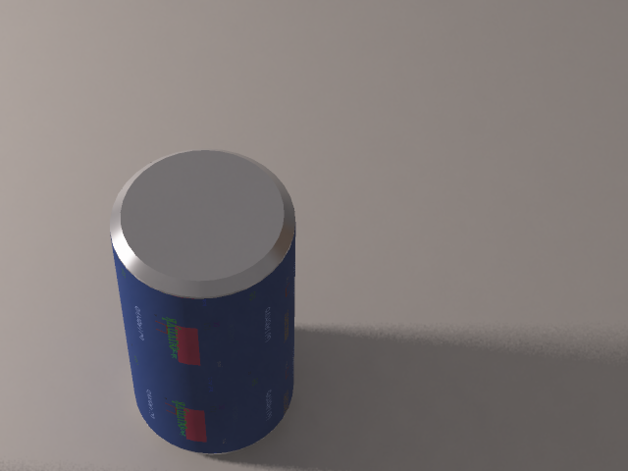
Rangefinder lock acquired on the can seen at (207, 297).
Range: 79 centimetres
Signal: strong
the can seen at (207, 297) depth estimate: 79 centimetres.
